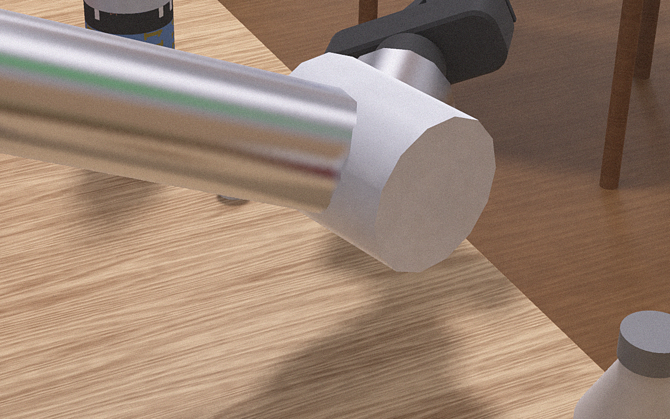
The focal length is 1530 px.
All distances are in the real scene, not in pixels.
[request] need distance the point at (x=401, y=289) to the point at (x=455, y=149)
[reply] Around 165 mm.
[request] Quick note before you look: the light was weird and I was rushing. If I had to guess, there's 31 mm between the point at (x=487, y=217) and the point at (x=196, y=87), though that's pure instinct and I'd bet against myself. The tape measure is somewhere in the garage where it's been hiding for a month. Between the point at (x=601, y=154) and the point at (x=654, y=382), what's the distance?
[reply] Around 1752 mm.
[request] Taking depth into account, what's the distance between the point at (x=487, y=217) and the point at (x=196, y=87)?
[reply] Around 1472 mm.
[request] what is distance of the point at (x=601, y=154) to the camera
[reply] Around 2362 mm.
